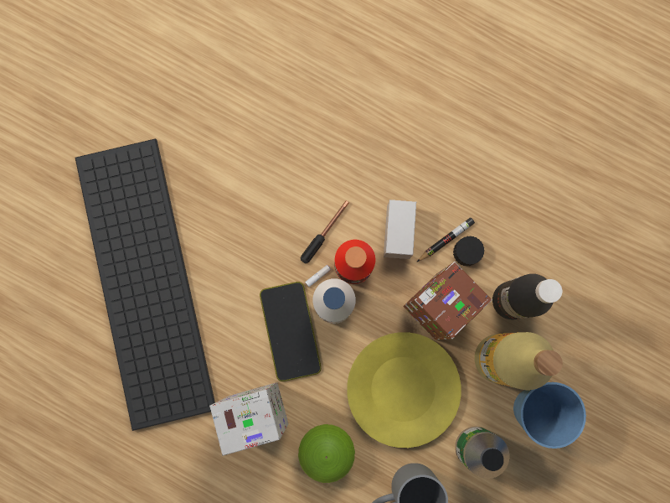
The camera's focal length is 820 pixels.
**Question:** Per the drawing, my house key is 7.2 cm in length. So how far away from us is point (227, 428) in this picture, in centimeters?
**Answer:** The camera is 105.2 cm from point (227, 428).

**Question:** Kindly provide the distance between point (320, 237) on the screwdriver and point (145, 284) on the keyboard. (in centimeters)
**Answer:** Approximately 27.9 cm.

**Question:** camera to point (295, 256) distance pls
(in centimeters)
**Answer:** The depth is 128.8 cm.

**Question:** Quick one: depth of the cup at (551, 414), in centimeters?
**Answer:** Depth: 125.7 cm.

